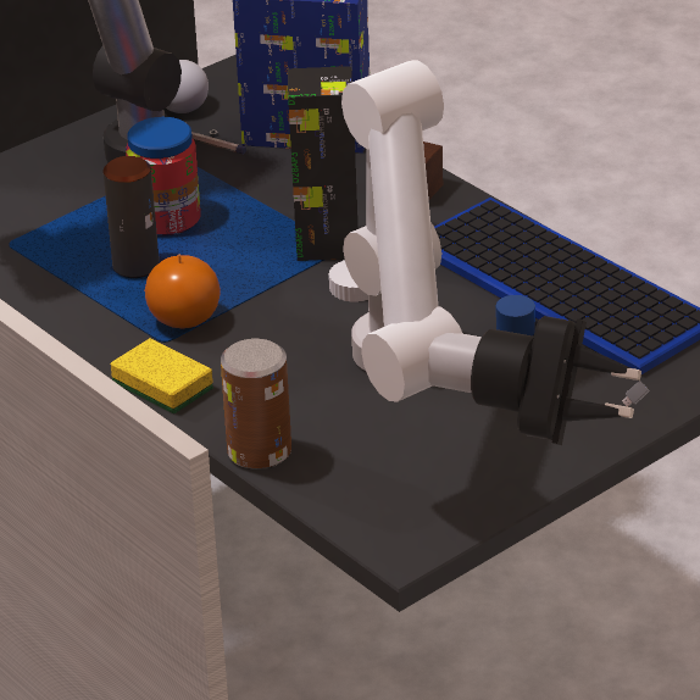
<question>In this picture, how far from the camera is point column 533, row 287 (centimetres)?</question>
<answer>294cm</answer>
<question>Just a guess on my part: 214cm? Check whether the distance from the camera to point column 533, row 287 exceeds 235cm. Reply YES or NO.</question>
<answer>YES</answer>
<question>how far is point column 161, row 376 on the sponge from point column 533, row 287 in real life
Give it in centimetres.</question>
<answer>43cm</answer>
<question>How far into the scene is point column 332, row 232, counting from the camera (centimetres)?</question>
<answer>300cm</answer>
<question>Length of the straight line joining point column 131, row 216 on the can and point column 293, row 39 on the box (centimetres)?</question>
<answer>34cm</answer>
